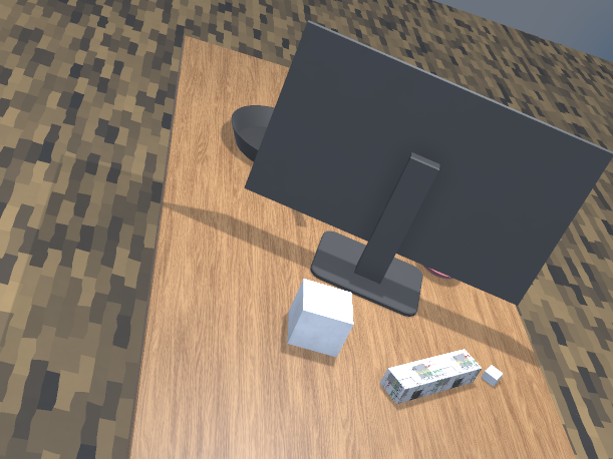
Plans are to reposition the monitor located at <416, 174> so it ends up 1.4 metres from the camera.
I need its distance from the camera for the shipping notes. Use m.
1.57 metres
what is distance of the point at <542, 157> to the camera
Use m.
1.53 metres
